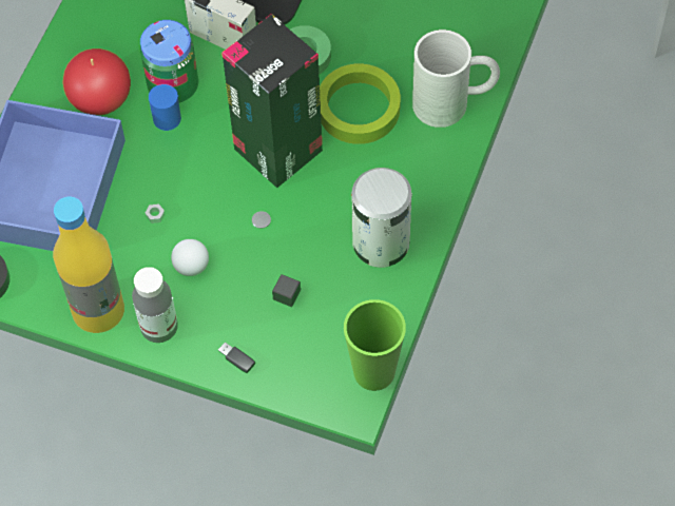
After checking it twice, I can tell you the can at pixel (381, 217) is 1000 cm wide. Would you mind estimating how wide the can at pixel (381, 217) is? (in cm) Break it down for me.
1000 cm can't be right, so I'll go by the picture.
Distance from the camera: about 198.6 cm
Opposite edges: (352, 217), (409, 217)
Apparent size = 409 - 352 = 57 px
Focal length: about 1790 px
True size = distance from the camera * apparent size / focal length = 198.6 * 57 / 1790 = 6.3 cm
